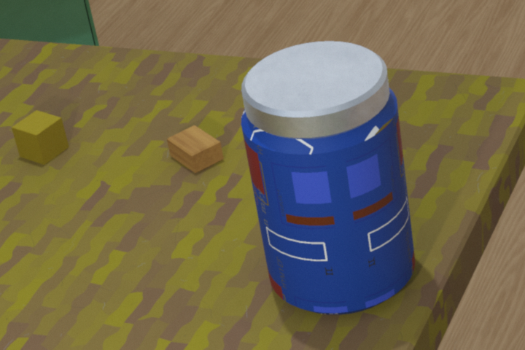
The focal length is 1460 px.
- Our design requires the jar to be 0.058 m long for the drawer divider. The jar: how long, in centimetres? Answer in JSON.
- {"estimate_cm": 13.3}
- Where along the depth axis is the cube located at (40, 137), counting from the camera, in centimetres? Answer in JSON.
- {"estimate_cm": 87.5}
